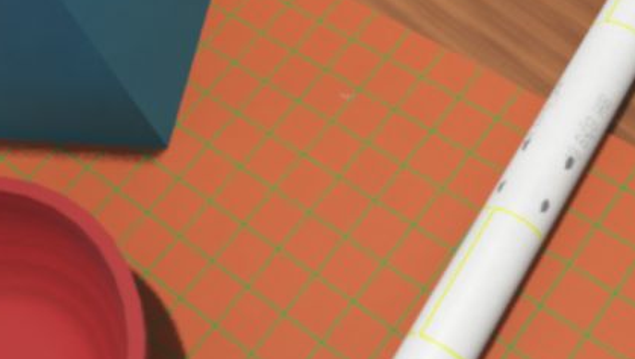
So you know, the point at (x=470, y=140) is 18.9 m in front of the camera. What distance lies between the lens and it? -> 18.9 m can't be right. It looks like about 18.9 cm.
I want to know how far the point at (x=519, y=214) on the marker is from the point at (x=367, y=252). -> Roughly 3.4 cm in a straight line.
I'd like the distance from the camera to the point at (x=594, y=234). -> It's roughly 17.3 cm from the lens.
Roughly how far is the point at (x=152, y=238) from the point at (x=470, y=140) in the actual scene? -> Somewhere around 7.3 cm.
